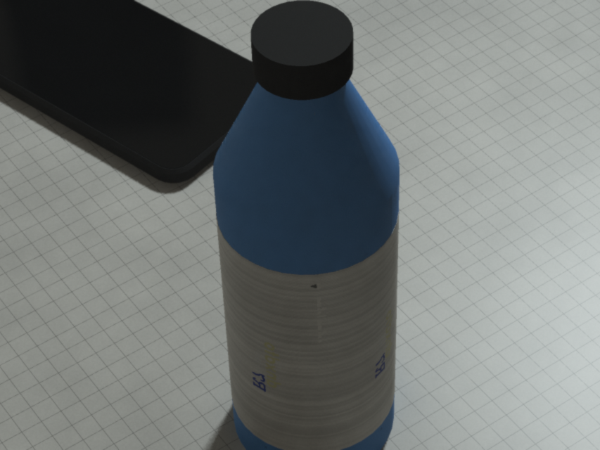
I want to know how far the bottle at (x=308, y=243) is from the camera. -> 52.2 centimetres
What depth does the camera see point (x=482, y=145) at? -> 72.7 centimetres
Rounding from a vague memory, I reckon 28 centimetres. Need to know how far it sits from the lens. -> 72.7 centimetres
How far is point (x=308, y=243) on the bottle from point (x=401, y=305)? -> 15 centimetres
